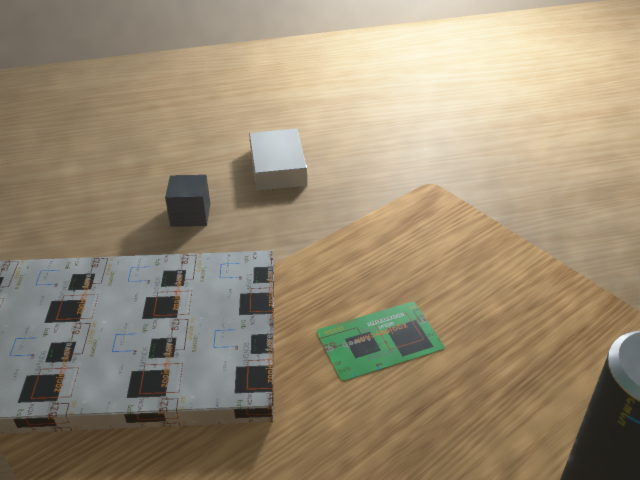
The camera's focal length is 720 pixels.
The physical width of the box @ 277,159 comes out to 5 centimetres.
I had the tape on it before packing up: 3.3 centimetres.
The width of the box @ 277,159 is 3.3 centimetres.
